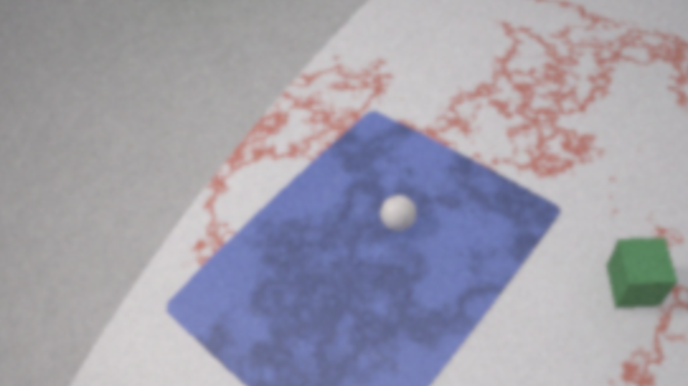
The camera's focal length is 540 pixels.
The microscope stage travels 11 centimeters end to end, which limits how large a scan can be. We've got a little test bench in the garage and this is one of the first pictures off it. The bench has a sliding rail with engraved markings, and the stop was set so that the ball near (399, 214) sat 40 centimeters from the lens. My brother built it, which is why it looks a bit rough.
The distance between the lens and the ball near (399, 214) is 40 centimeters.
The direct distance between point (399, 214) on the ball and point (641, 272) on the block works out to 18 centimeters.
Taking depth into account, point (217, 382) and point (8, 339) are 142 centimeters apart.
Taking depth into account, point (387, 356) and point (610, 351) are 16 centimeters apart.
